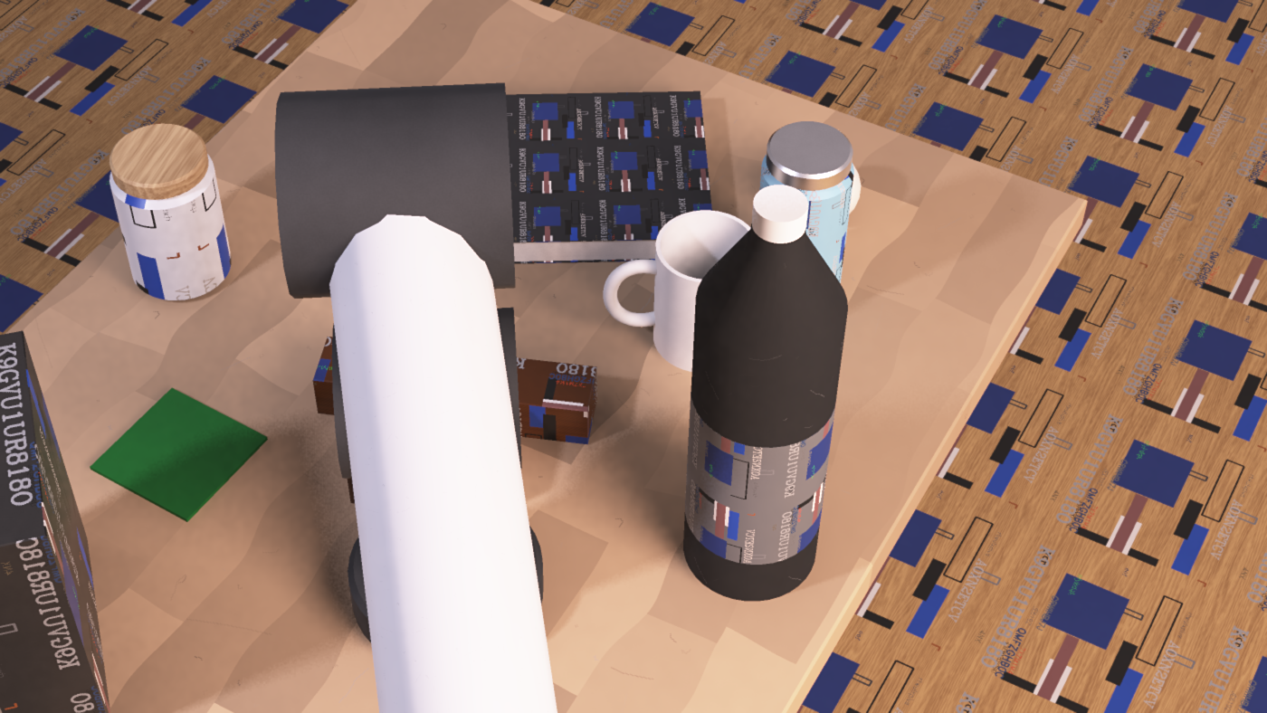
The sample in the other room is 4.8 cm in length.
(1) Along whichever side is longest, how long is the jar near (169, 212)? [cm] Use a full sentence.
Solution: The span of the jar near (169, 212) along its longest direction is 13 cm.
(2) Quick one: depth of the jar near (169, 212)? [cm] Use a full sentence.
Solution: The camera is separated from the jar near (169, 212) by 141 cm.
